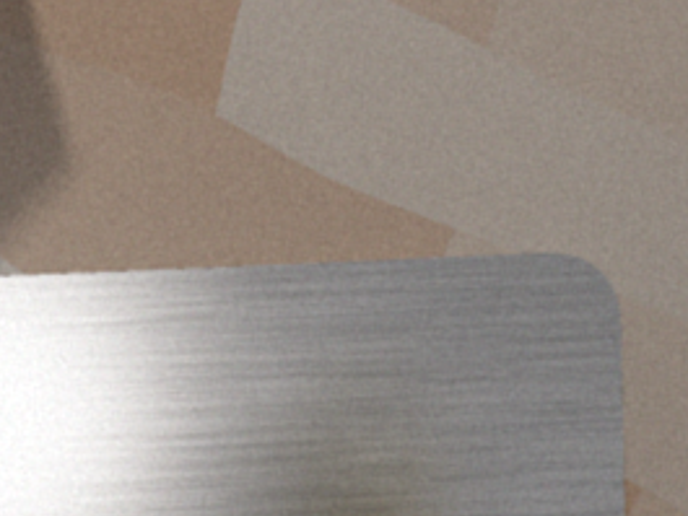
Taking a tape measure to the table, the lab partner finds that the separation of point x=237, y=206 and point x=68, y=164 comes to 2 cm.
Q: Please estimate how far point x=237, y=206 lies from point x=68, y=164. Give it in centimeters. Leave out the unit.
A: 2
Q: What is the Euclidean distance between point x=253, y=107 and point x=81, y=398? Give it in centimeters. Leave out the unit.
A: 3.9
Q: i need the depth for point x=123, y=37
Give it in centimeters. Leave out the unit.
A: 13.7
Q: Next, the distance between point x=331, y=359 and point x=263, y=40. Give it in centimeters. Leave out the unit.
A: 3.8
